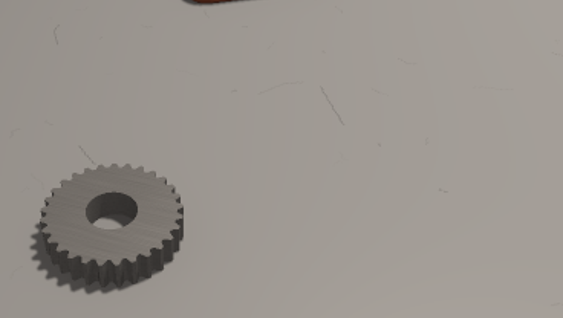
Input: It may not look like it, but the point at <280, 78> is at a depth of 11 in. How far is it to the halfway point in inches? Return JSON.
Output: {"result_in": 5.5}
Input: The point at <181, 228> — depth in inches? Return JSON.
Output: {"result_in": 7.8}
